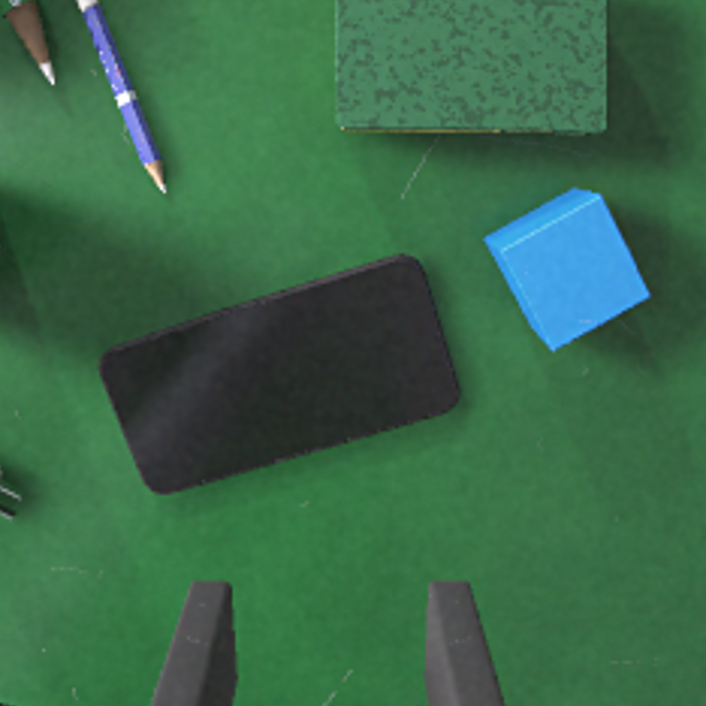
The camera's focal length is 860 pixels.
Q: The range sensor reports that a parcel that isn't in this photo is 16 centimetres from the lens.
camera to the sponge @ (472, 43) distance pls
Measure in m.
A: About 0.318 m from the camera.
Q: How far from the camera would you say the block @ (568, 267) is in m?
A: Its depth is about 0.332 m.
